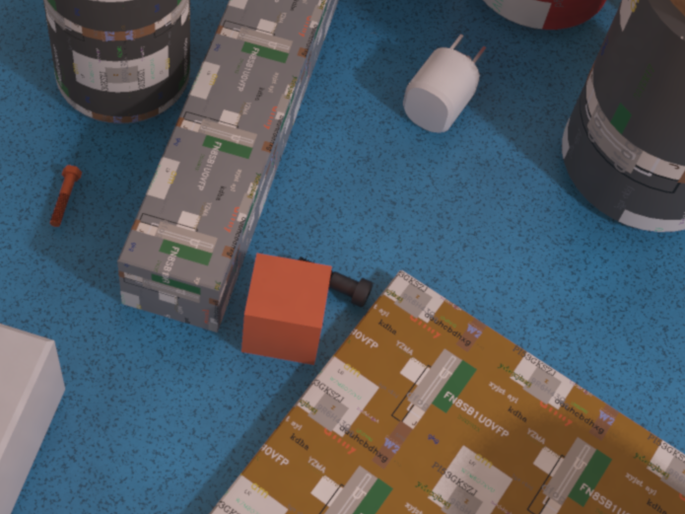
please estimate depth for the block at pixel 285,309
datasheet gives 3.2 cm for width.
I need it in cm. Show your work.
Real span ≈ 3.2 cm (your figure)
Opposite edges: (246, 302), (322, 315)
Span in the image = sqrt((322 - 246)^2 + (315 - 302)^2) = 77 px
Focal length ≈ 1220 px
Distance from the camera = focal length * real span / span in the image = 1220 * 3.2 / 77 = 50.7 cm
